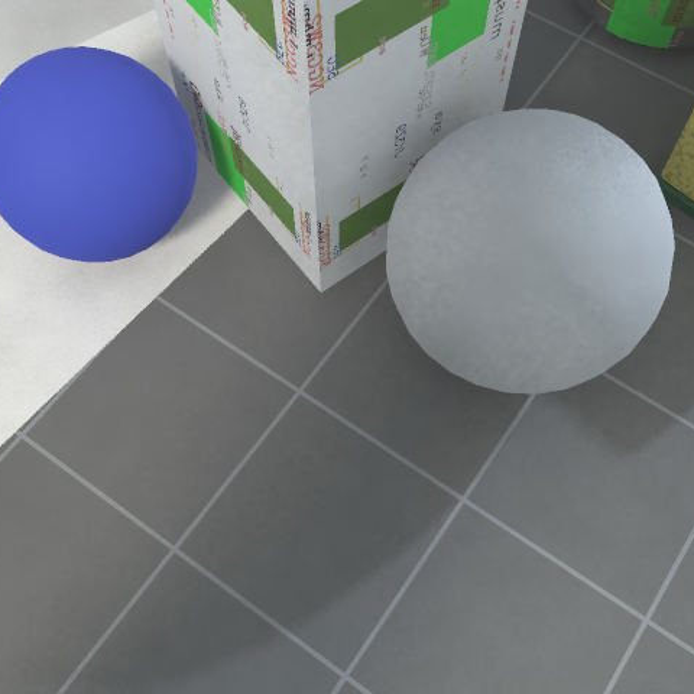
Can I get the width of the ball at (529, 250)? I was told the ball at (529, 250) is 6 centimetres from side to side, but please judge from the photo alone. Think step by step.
Depth ≈ 20.9 cm
Edges: (388, 241), (671, 261)
Size in pixels = √((671 − 388)² + (261 − 241)²) = 284 px
Focal length ≈ 900 px
Physical size = depth × size in pixels ÷ focal length = 20.9 × 284 ÷ 900 = 6.6 cm
